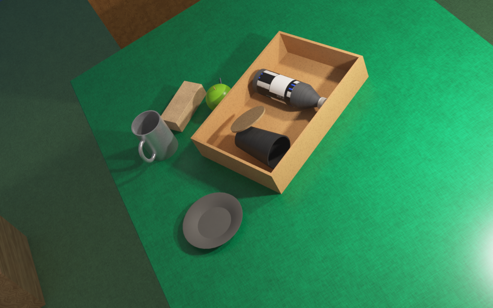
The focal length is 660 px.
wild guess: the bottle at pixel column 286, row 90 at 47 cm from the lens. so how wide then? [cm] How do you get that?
Depth ~ 161.4 cm
Edges: (284, 103), (293, 79)
Size in pixels = sqrt((293 - 284)**2 + (103 - 79)**2) = 26 px
Actual size = depth * size in pixels / focal length = 161.4 * 26 / 660 = 6.4 cm
